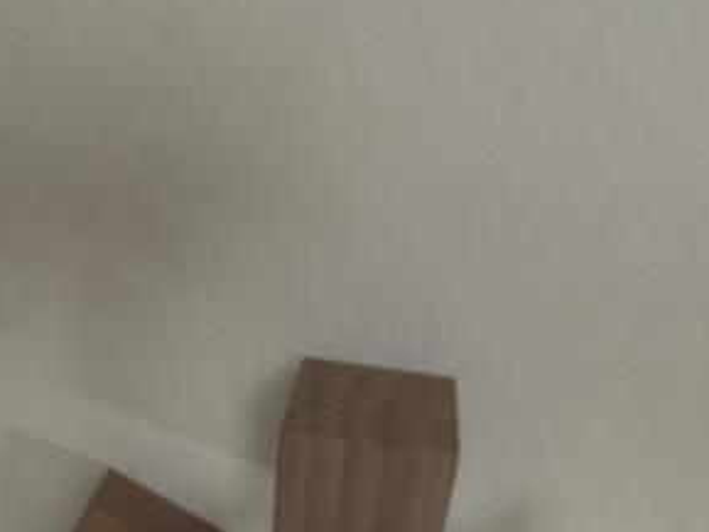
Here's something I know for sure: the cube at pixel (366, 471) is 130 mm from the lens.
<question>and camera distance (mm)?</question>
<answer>130</answer>
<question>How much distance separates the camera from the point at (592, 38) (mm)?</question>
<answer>132</answer>
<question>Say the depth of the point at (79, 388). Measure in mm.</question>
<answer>165</answer>
